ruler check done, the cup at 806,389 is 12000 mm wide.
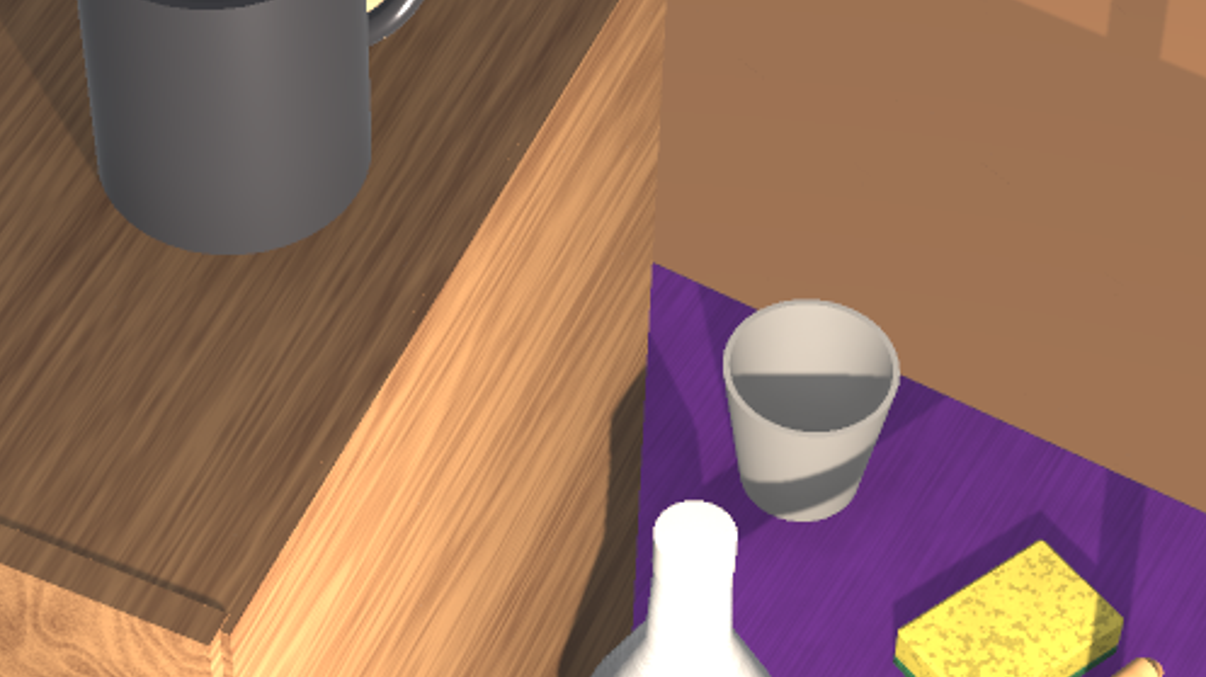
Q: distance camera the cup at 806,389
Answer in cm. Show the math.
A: 12000 mm can't be right, so I'll go by the picture.
True size: about 7.6 cm
Edges: (724, 376), (877, 438)
Apparent size = sqrt((877 - 724)^2 + (438 - 376)^2) = 165 px
Focal length: about 3620 px
Distance = focal length * true size / apparent size = 3620 * 7.6 / 165 = 166.7 cm
